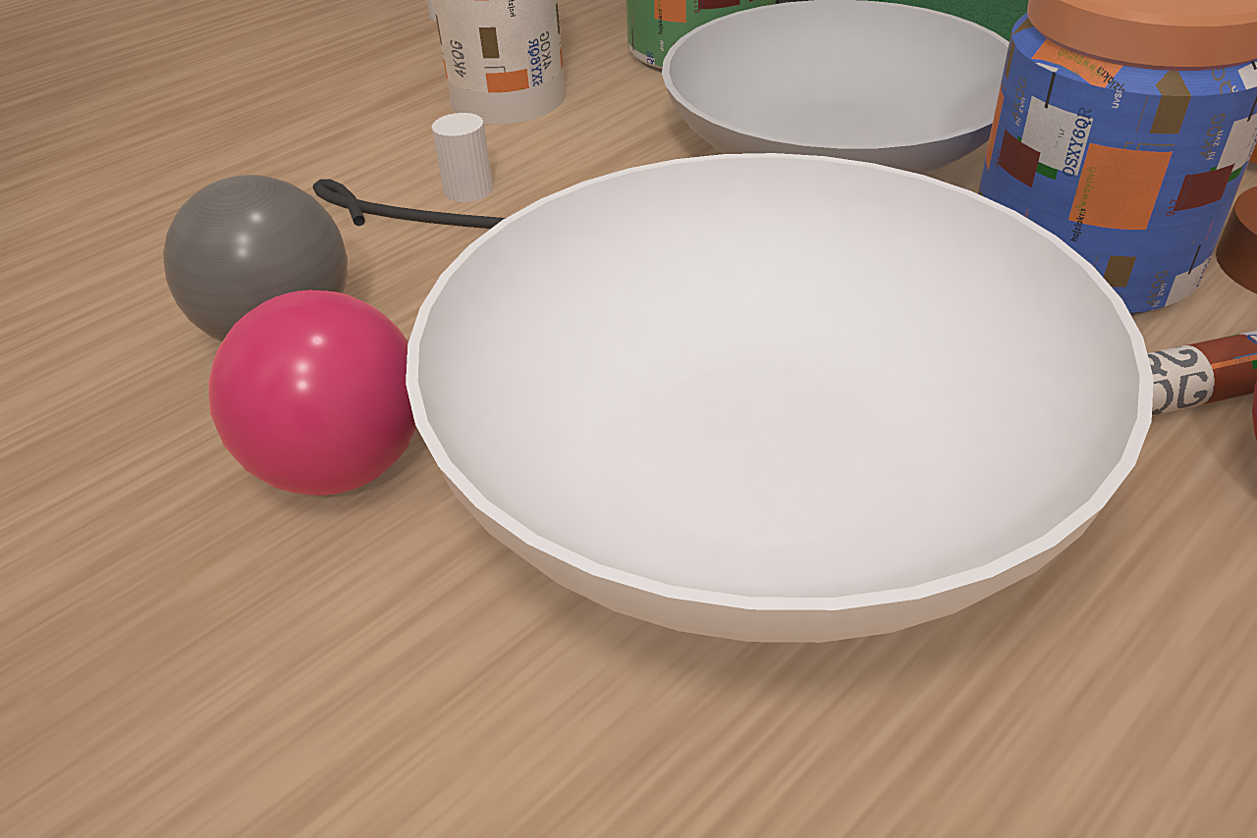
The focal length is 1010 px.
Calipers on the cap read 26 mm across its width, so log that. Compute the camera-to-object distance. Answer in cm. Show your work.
Real span = 2.6 cm (as stated)
Edges: (438, 161), (487, 153)
Apparent span = √((487 − 438)² + (161 − 153)²) = 50 px
Distance from the camera = focal length × real span ÷ apparent span = 1010 × 2.6 ÷ 50 = 52.5 cm
